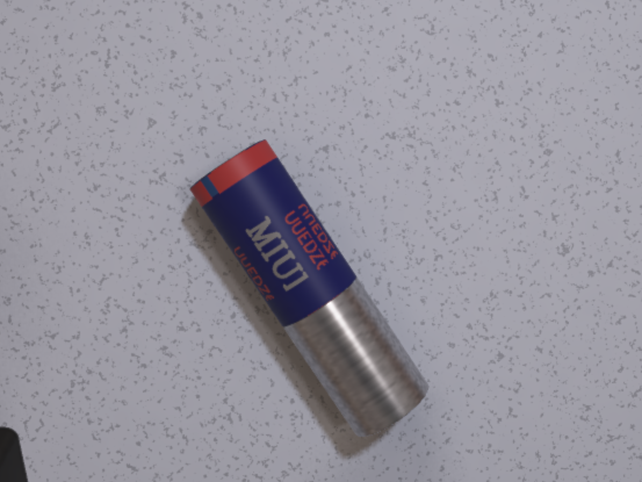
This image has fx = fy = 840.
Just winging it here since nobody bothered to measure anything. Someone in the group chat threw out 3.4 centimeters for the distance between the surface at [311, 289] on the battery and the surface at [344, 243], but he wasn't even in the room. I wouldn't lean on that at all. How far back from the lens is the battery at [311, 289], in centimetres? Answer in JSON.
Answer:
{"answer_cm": 18.6}
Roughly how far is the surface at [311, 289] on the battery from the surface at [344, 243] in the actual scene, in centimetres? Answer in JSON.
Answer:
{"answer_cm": 2.5}
